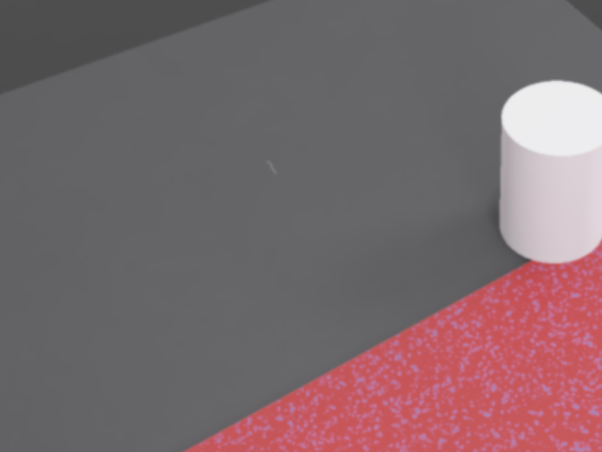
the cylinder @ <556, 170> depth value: 0.362 m
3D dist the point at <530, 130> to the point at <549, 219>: 0.032 m
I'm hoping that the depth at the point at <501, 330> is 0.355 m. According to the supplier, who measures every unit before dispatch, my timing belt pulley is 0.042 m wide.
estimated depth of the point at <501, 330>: 0.374 m
